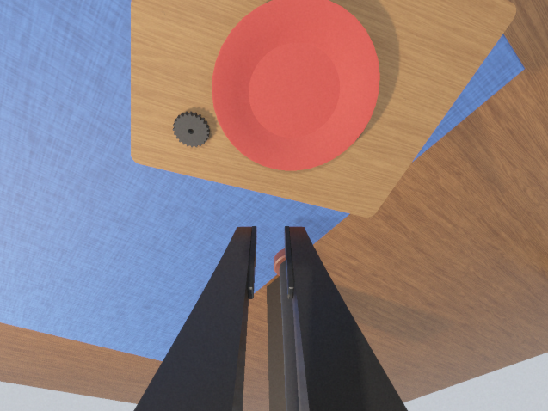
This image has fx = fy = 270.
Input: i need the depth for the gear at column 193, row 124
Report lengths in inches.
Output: 15.6in
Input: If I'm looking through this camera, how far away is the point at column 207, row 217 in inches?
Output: 20.7in
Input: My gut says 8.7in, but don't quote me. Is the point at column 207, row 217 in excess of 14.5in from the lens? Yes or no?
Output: yes
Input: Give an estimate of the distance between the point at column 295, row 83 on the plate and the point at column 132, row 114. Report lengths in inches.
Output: 9.3in
